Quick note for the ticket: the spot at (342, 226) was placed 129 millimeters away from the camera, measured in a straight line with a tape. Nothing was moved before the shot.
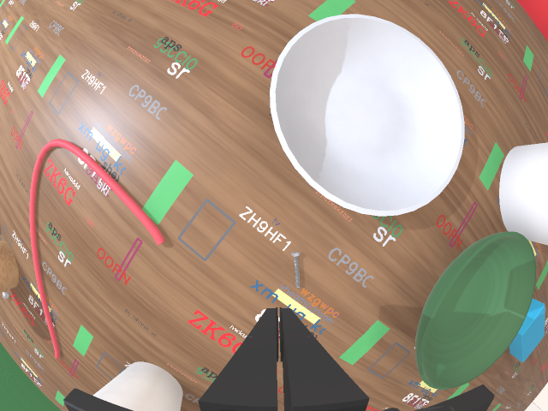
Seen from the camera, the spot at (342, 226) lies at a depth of 129 millimeters.
